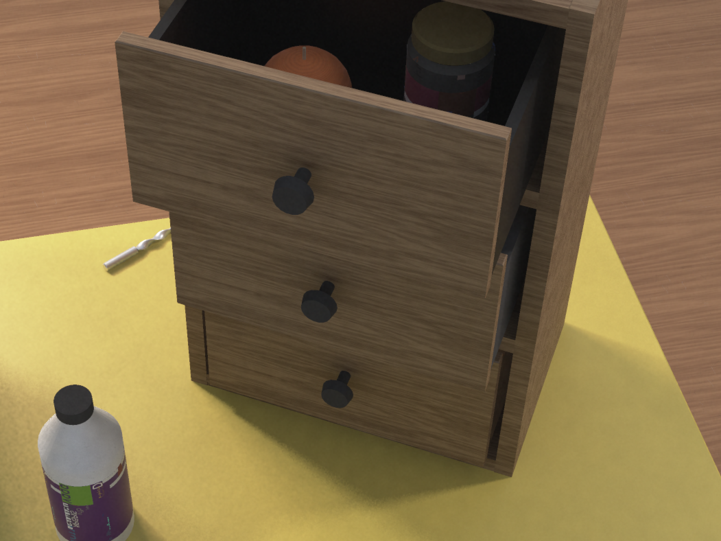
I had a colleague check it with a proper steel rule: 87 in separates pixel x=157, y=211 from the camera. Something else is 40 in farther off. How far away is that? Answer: That comes to 127 in.
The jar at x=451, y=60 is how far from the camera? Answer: The depth of the jar at x=451, y=60 is 36.4 in.
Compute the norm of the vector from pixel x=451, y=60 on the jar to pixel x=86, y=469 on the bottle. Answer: Straight-line distance, pixel x=451, y=60 on the jar to pixel x=86, y=469 on the bottle: 15.2 in.
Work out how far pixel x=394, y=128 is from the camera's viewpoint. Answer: Relative to the camera, pixel x=394, y=128 sits at a depth of 32.6 in.
